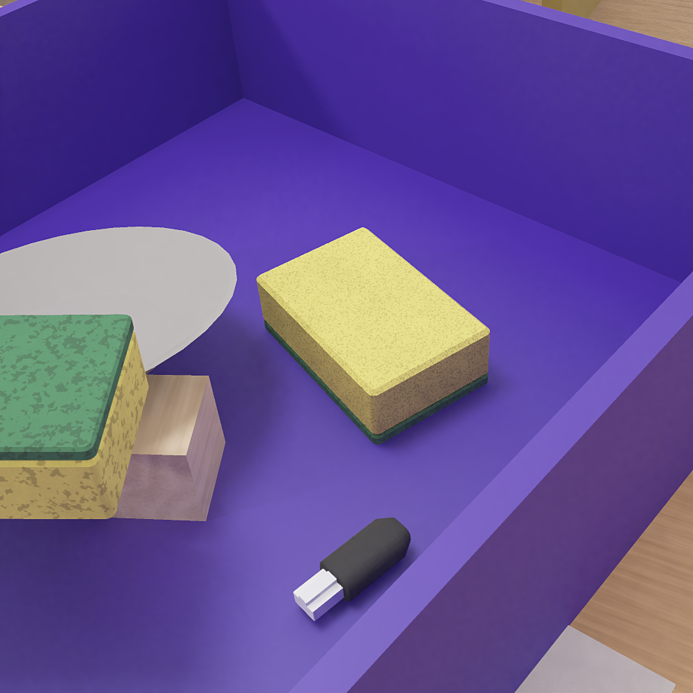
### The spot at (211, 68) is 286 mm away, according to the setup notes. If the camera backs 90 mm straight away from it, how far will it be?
376 mm

